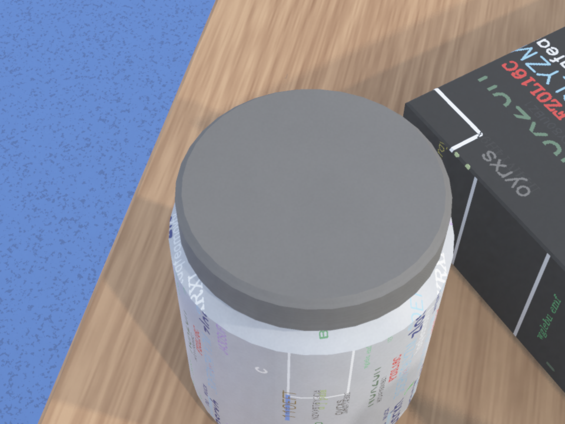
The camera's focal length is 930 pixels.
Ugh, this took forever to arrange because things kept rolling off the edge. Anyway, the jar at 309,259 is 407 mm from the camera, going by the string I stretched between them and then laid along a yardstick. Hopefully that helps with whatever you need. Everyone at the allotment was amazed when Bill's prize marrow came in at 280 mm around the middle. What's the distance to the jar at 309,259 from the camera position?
407 mm
